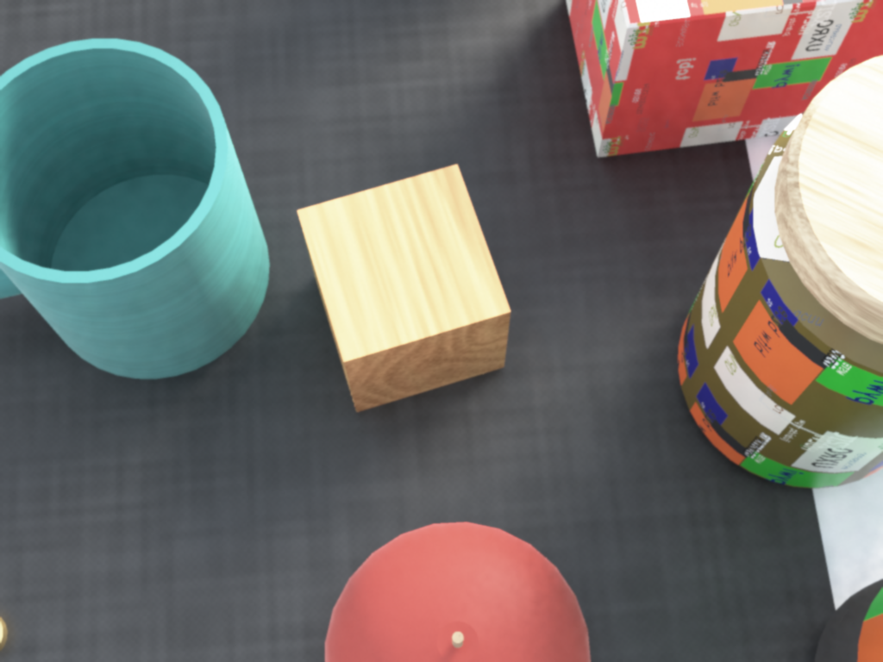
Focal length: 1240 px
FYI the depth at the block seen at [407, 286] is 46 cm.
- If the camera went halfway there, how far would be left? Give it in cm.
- 23 cm
